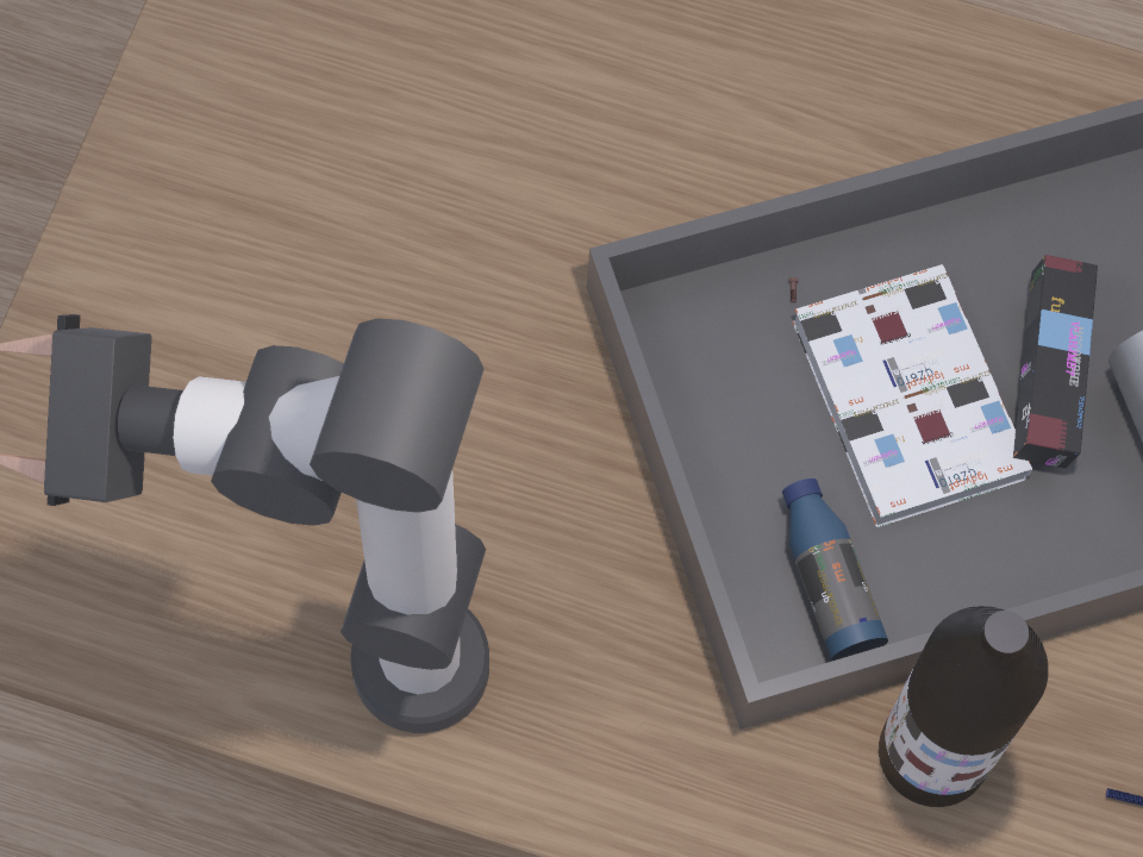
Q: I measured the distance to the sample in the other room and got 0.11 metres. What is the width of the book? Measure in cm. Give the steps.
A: Distance ~ 210.7 cm
Edge pixels: (834, 425), (985, 364)
Size in the image = sqrt((985 - 834)**2 + (425 - 364)**2) = 163 px
Focal length ~ 2570 px
True size = distance * size in the image / focal length = 210.7 * 163 / 2570 = 13.4 cm
